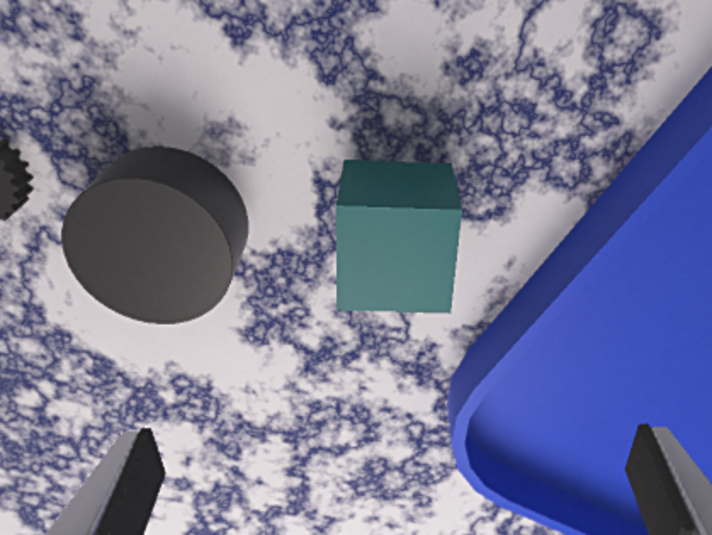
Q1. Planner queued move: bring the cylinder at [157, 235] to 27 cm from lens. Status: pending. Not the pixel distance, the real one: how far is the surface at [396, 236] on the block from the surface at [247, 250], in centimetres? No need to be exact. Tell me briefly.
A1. Approximately 7 cm.

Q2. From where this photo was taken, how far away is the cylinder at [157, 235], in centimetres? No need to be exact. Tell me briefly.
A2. 21 cm from the camera.

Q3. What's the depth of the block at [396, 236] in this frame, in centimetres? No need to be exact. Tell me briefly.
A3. Approximately 20 cm.

